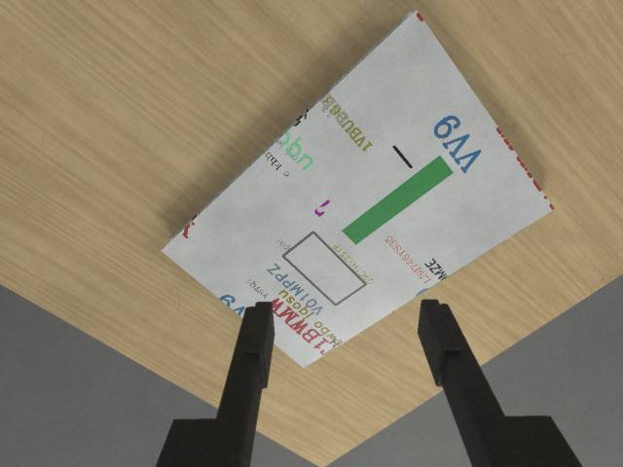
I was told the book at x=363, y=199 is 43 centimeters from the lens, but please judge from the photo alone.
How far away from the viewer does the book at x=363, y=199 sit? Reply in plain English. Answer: Around 21.6 centimeters.
